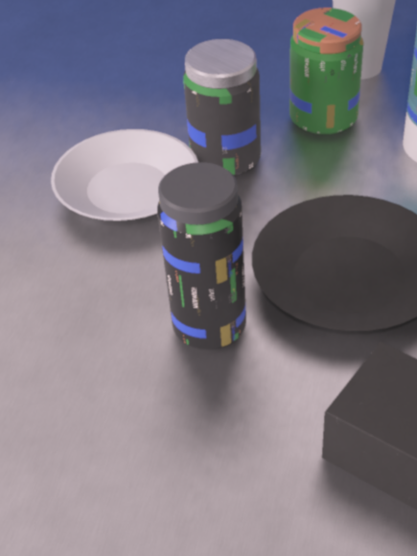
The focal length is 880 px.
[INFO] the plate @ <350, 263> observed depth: 79cm
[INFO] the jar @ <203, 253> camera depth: 65cm
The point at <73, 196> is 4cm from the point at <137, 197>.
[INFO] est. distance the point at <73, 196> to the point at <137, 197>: 4cm
